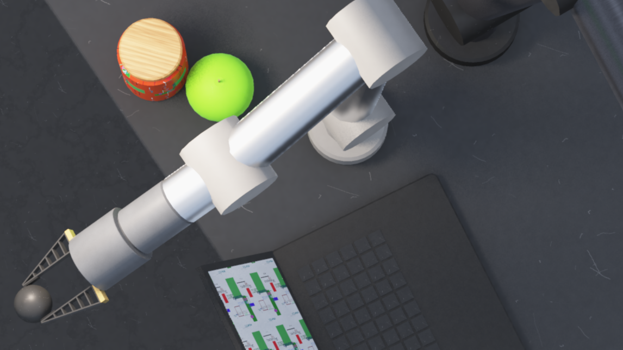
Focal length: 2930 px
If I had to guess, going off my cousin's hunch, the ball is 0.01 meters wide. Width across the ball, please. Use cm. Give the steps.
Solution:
Distance from the camera ≈ 324.7 cm
Endpoints: (19, 317), (46, 290)
Size in the image = √((46 - 19)² + (317 - 290)²) = 38 px
Real size = distance from the camera · size in the image / focal length = 324.7 · 38 / 2930 = 4.2 cm
